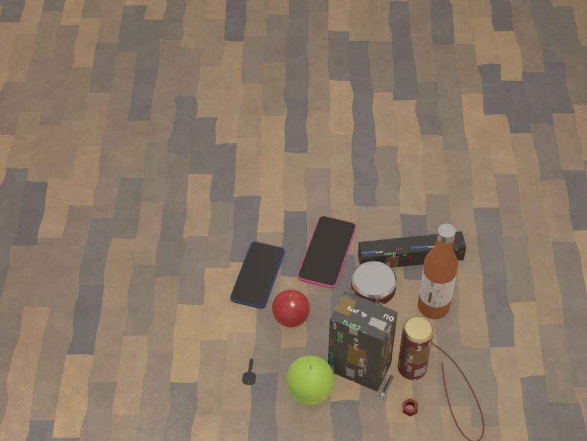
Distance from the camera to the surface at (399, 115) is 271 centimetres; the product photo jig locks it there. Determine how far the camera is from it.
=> 271 centimetres
